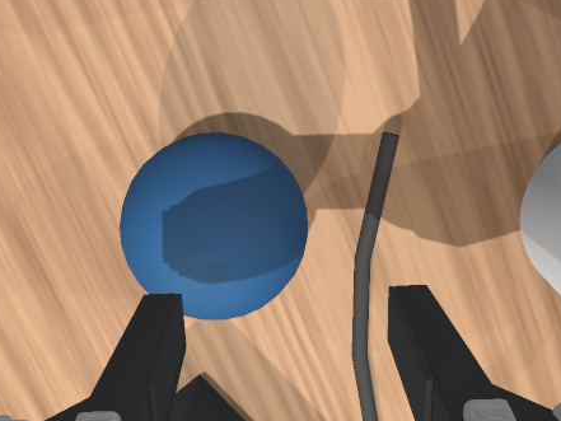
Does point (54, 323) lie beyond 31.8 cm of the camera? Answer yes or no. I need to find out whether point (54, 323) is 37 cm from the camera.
No.
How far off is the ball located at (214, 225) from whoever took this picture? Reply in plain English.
The z-distance from the camera to the ball located at (214, 225) is 18.1 cm.
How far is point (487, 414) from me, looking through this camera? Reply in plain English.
Relative to the camera, point (487, 414) sits at a depth of 9.1 cm.
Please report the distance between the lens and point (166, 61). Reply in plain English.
The distance from the camera to point (166, 61) is 23.2 cm.
